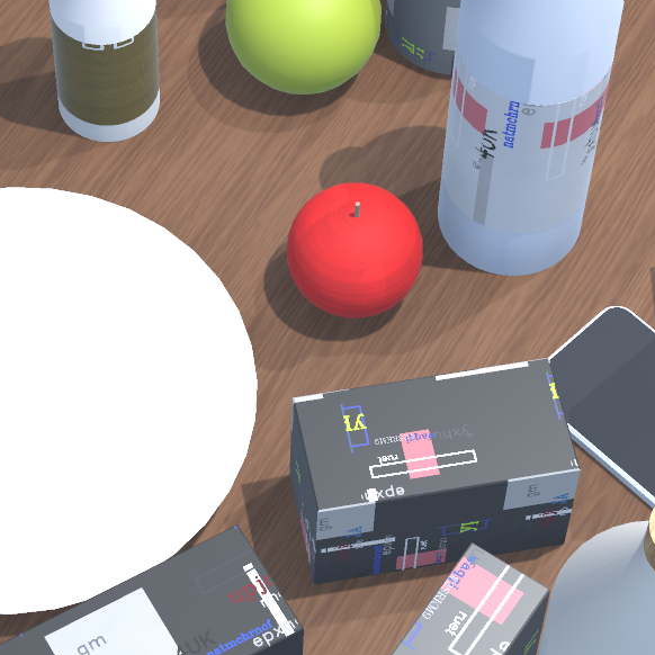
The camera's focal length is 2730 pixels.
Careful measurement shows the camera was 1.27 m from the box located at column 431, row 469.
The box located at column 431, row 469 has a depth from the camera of 1.27 m.
